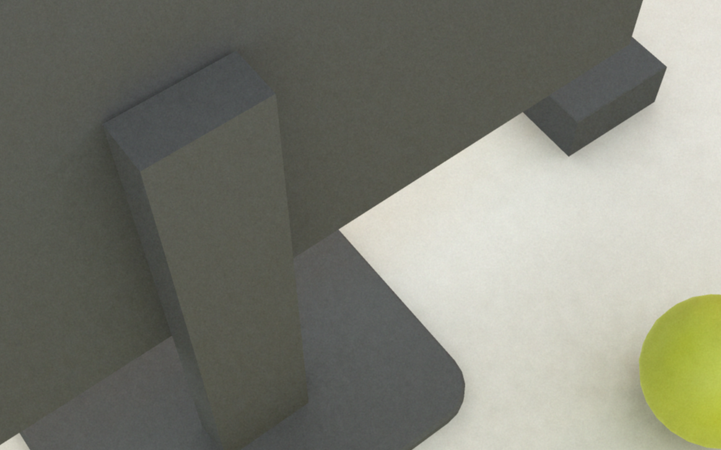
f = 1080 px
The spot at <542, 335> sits 64 cm from the camera.
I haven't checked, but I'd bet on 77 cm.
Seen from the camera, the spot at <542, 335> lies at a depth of 64 cm.
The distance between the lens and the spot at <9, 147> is 35 cm.
